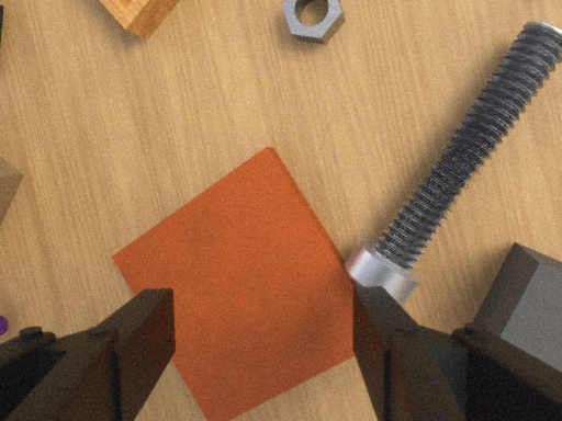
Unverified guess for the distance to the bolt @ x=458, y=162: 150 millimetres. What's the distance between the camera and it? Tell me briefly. I'd say 151 millimetres.
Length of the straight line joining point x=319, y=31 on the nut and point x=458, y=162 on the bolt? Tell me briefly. Roughly 67 millimetres in a straight line.
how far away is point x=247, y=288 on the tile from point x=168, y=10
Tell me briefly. roughly 117 millimetres
